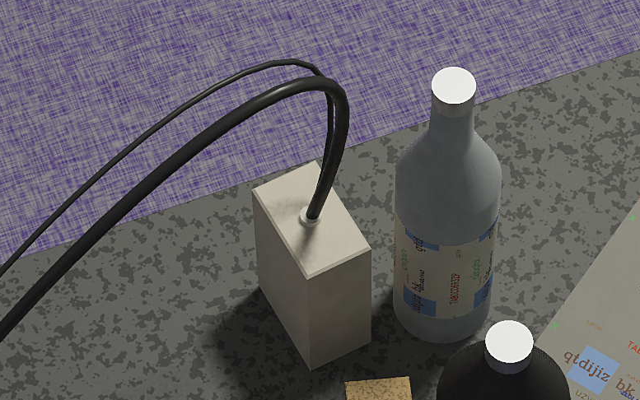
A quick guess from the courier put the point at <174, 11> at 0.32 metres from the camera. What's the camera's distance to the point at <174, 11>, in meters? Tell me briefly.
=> About 3.05 metres from the camera.
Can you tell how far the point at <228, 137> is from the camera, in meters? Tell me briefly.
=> Its depth is about 2.95 metres.
